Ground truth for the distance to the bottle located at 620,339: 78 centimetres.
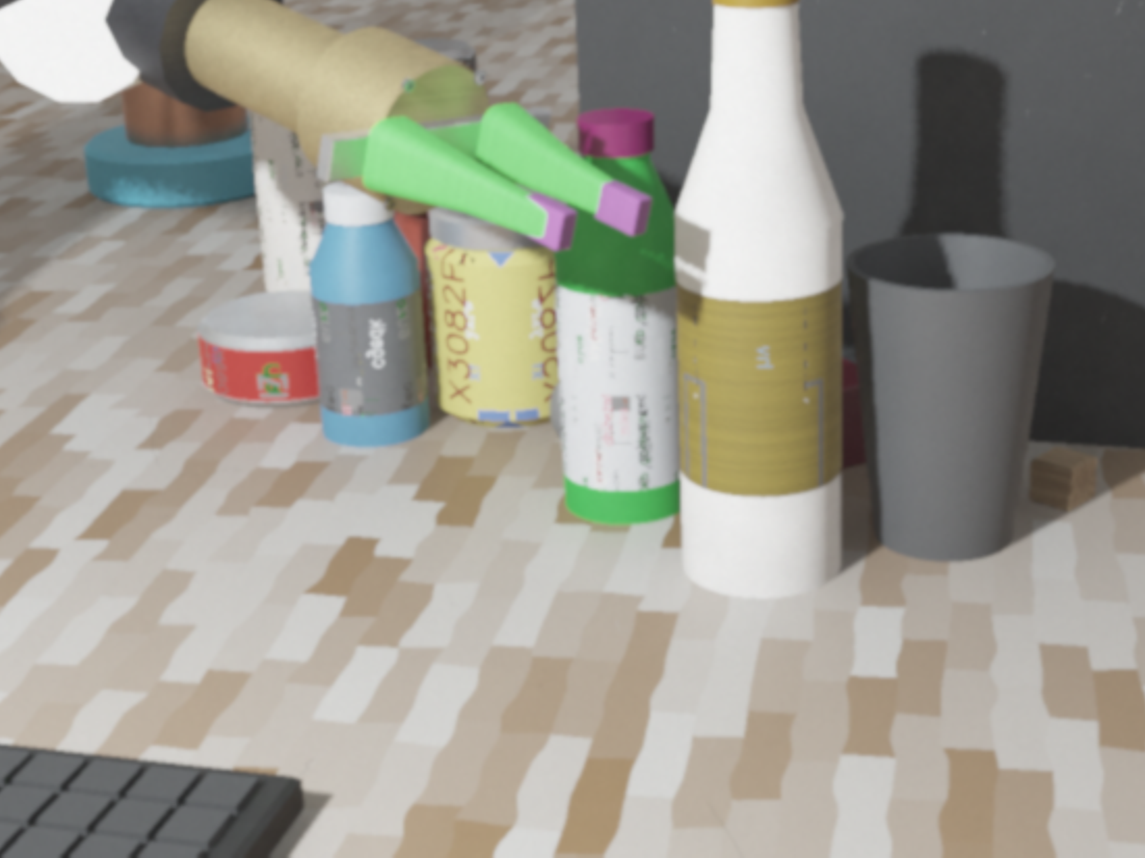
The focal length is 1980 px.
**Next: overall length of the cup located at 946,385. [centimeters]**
12.9 centimeters end to end.

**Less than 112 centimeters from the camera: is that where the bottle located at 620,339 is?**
Yes.

